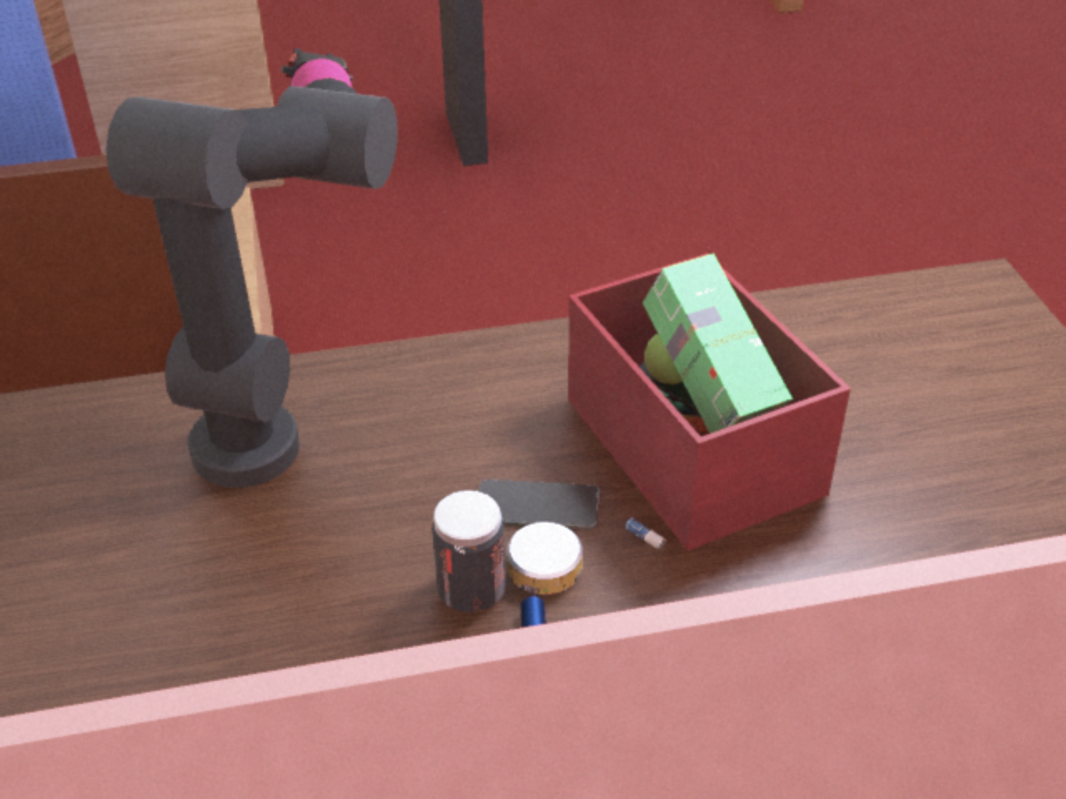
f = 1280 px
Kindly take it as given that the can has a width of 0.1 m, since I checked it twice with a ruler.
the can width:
0.1 m
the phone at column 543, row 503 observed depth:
1.83 m
